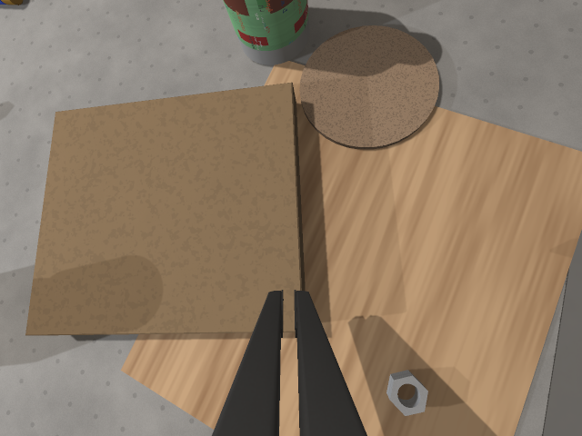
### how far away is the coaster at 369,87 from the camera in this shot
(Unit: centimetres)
20.7 cm

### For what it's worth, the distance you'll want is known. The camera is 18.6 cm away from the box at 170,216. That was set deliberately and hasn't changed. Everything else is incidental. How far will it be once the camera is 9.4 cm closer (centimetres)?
9.2 cm

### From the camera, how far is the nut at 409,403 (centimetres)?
16.5 cm

